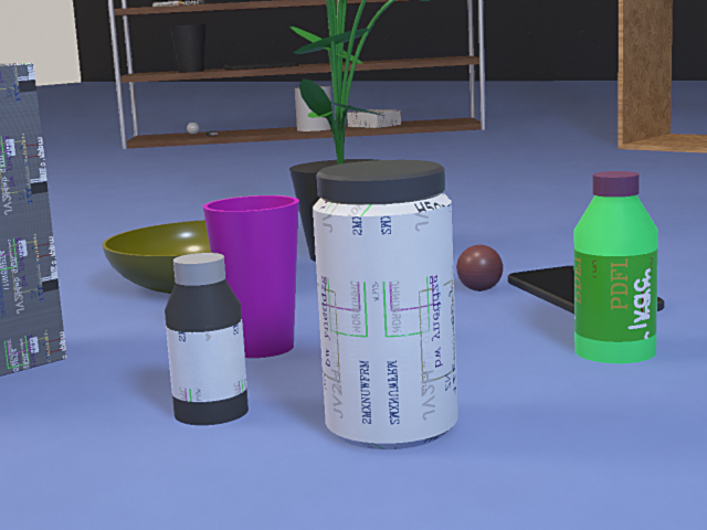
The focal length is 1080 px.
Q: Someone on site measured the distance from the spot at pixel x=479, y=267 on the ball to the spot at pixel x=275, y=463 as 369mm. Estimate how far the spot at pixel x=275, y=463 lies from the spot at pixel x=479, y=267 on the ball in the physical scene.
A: 369mm
